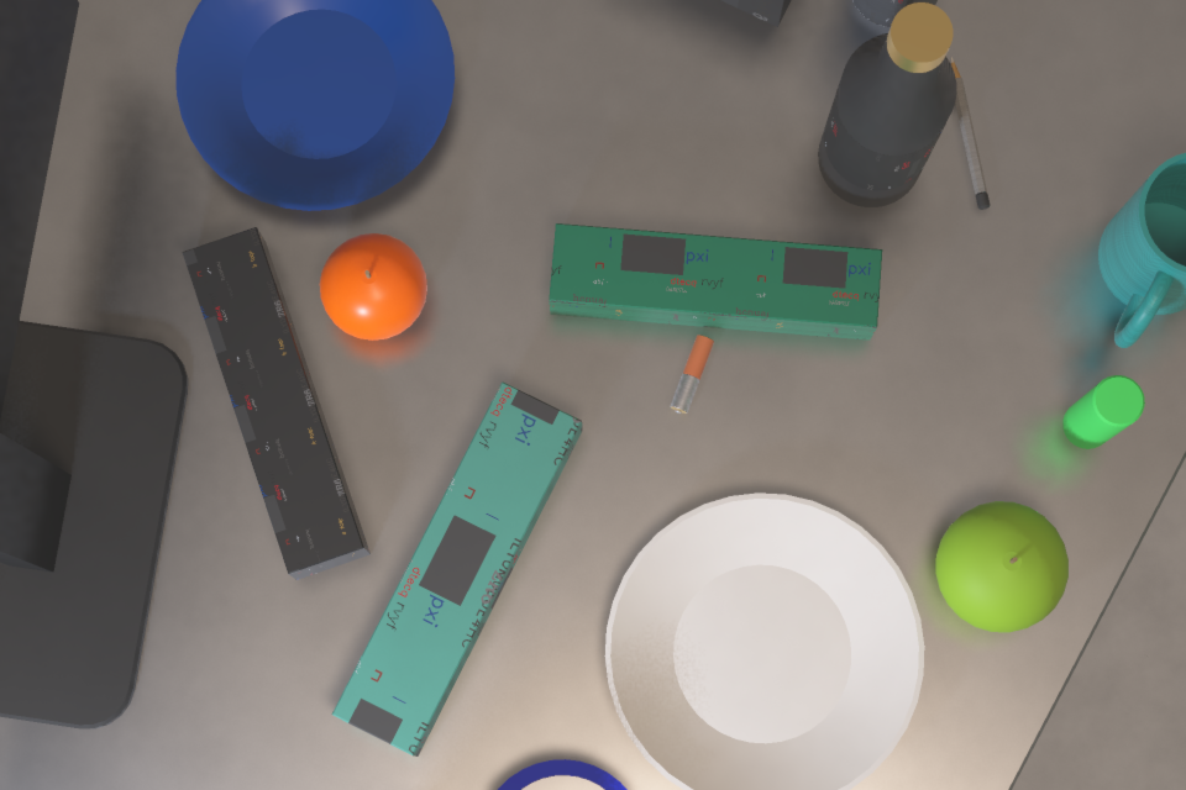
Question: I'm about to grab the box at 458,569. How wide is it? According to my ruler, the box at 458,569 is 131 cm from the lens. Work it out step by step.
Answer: Distance ≈ 131.0 cm (as stated)
Endpoints: (417, 548), (501, 590)
Size in the image = √((501 - 417)² + (590 - 548)²) = 94 px
Focal length ≈ 2430 px
True size = distance · size in the image / focal length = 131.0 · 94 / 2430 = 5.1 cm
